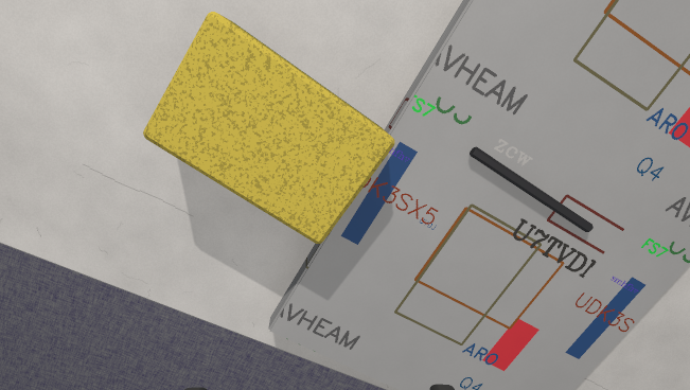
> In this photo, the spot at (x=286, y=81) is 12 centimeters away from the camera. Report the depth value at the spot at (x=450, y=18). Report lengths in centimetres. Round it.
About 14 centimeters
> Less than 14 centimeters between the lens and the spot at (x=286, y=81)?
Yes
